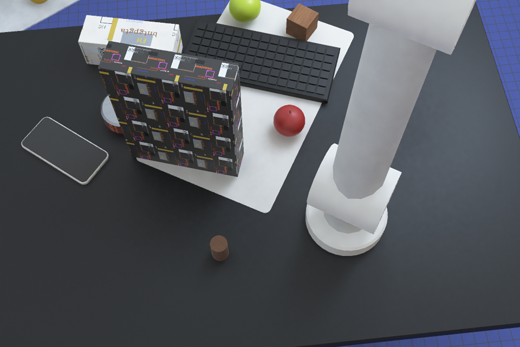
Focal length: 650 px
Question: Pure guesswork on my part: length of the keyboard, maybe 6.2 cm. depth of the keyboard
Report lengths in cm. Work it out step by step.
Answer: True size ~ 30.0 cm
Opposite edges: (187, 45), (333, 75)
Apparent size = sqrt((333 - 187)**2 + (75 - 45)**2) = 149 px
Distance from the camera = focal length * true size / apparent size = 650 * 30.0 / 149 = 130.9 cm
